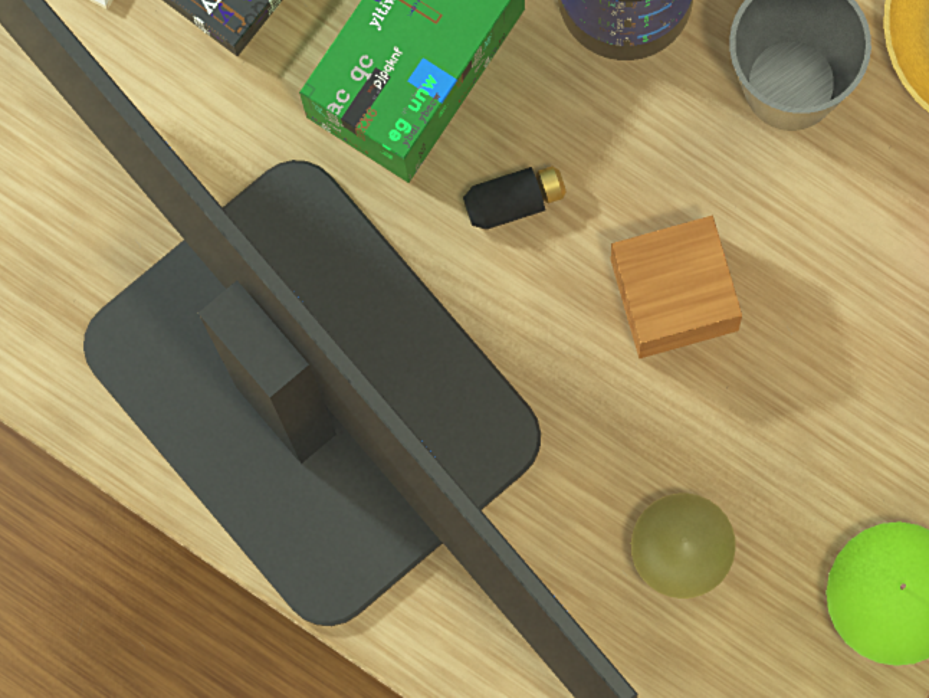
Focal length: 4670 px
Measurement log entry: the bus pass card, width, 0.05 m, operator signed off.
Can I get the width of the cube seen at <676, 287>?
About 0.06 m.

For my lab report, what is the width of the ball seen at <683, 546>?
Around 0.06 m across.

